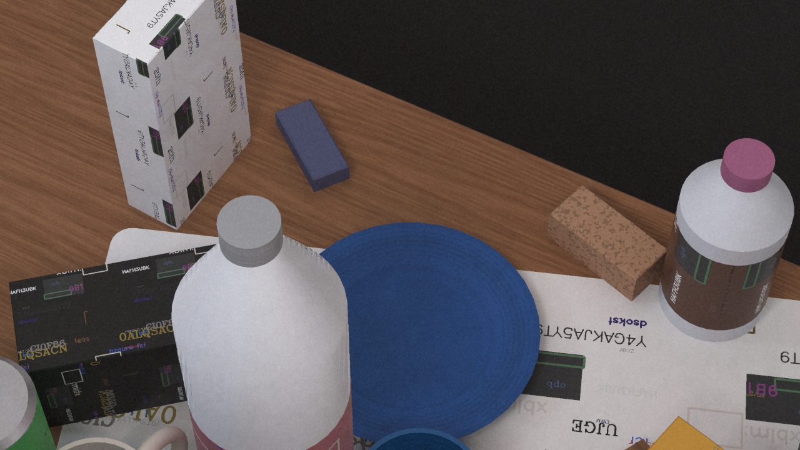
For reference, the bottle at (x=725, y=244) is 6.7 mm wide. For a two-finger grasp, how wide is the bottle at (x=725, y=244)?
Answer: I think there's been a mix-up: it looks like 6.7 cm, not 6.7 mm.
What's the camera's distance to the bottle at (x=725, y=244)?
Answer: about 106.8 cm
